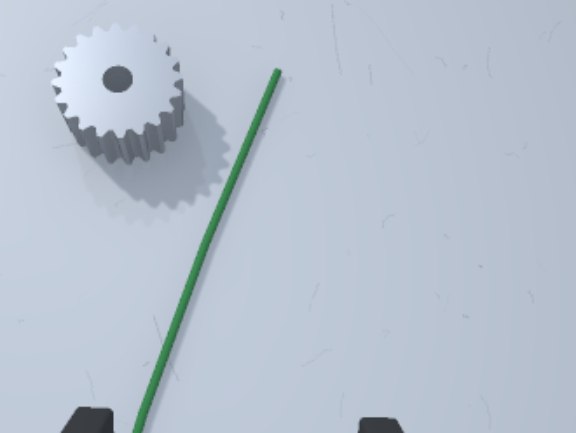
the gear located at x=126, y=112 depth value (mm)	188
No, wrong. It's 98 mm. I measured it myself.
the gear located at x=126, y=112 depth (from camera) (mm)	98
